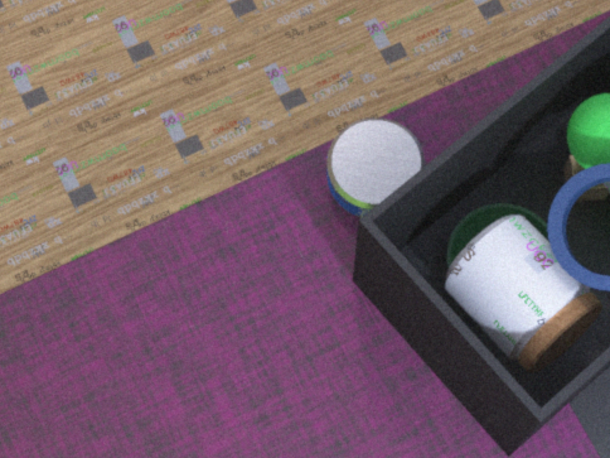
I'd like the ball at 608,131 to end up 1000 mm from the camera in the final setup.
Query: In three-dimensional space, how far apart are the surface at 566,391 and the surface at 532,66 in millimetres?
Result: 376 mm
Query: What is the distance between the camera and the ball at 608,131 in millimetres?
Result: 1091 mm
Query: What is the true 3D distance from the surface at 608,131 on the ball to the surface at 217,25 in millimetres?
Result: 1273 mm
